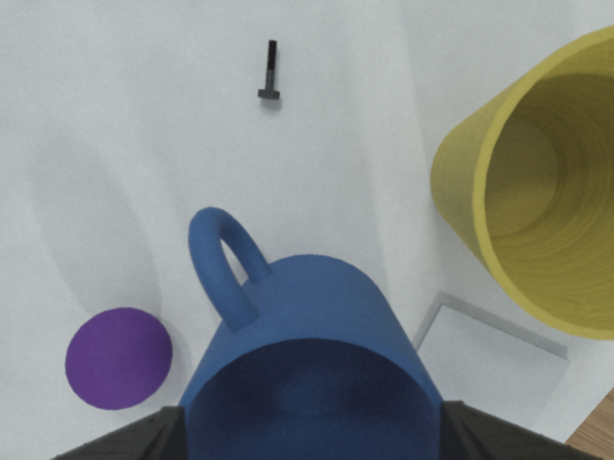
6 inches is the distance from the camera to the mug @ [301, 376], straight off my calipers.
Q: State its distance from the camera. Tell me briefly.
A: It's 6 inches away.
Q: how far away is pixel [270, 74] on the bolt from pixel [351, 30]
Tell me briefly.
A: 1.2 inches
